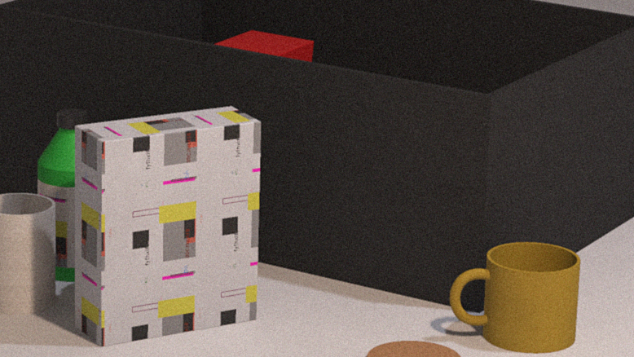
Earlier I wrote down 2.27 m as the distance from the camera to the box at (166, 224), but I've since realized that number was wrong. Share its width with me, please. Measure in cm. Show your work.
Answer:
Depth ≈ 224.4 cm
Opposite edges: (75, 226), (257, 226)
Size in pixels = 257 - 75 = 182 px
Focal length ≈ 2380 px
Actual size = depth × size in pixels / focal length = 224.4 × 182 / 2380 = 17.2 cm
